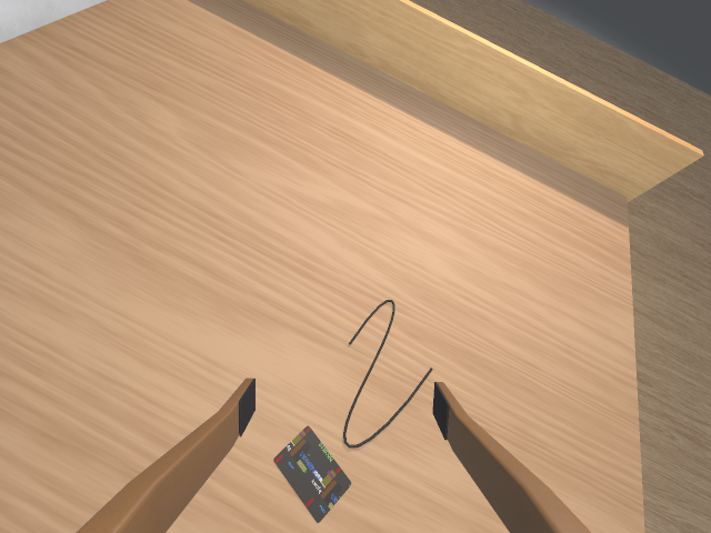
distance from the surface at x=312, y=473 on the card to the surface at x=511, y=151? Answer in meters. I get 0.785 metres.
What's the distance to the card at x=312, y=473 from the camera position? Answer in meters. I'd estimate 0.355 metres.
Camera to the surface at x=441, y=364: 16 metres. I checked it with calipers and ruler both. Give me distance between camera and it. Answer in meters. I think there's been a mix-up: it looks like 0.451 metres, not 16 metres.
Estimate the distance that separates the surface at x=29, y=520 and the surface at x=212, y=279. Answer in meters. Close to 0.293 metres.
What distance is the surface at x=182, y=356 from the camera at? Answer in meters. I'd say 0.38 metres.
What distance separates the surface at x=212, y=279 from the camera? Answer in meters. Somewhere near 0.432 metres.
